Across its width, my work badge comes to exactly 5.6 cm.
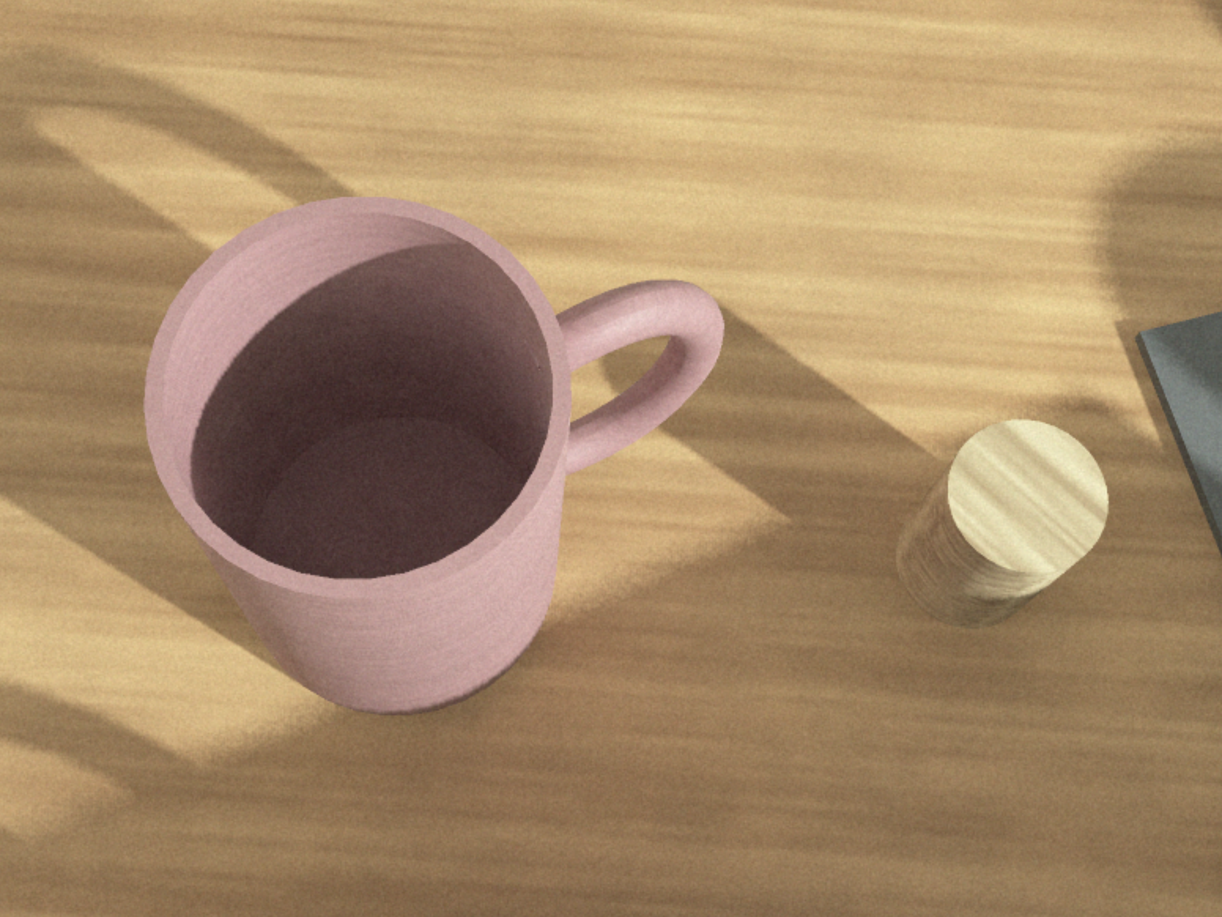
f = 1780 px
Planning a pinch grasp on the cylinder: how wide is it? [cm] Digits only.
2.9
